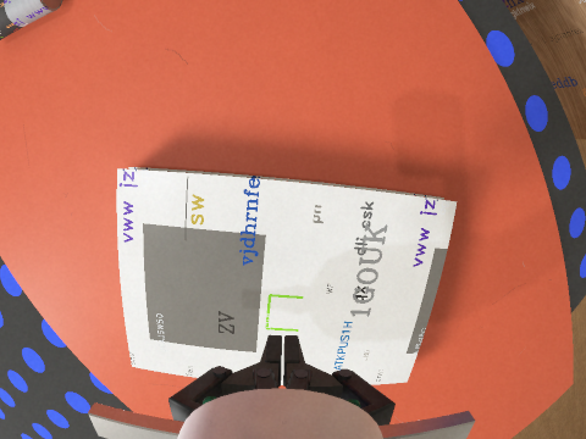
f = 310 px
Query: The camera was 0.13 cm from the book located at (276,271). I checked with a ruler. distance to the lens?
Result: Roughly 16.7 cm. The 0.13 cm figure must have the wrong number or unit.
